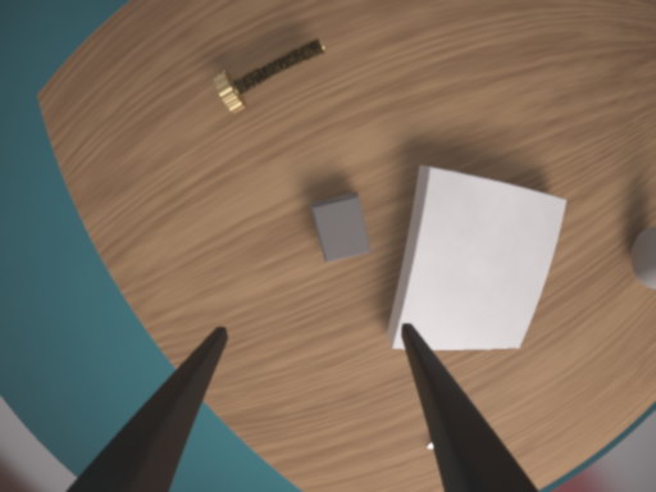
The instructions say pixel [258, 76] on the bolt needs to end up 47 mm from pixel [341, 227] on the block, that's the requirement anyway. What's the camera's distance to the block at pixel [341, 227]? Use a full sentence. In camera coordinates, the block at pixel [341, 227] has a depth of 189 mm.
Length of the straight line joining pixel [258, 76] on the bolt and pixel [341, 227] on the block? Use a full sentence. From pixel [258, 76] on the bolt to pixel [341, 227] on the block it is 109 mm.
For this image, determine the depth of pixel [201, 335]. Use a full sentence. Measured from the camera, pixel [201, 335] is 232 mm away.
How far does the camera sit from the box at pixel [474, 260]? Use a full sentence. The box at pixel [474, 260] sits 190 mm from the camera.
